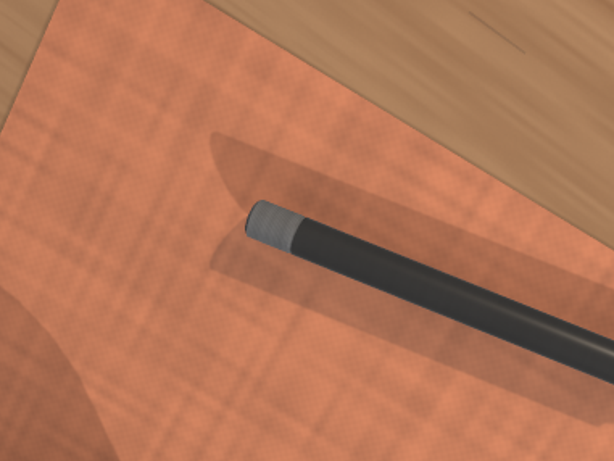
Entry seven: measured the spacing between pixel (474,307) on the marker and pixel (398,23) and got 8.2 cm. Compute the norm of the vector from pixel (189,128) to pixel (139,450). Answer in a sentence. The Euclidean distance from pixel (189,128) to pixel (139,450) measures 10.5 cm.
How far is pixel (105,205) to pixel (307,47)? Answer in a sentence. Measured point to point, pixel (105,205) and pixel (307,47) are 8 cm apart.
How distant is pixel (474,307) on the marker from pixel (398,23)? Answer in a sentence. As the crow flies, pixel (474,307) on the marker to pixel (398,23) is 8.2 cm.
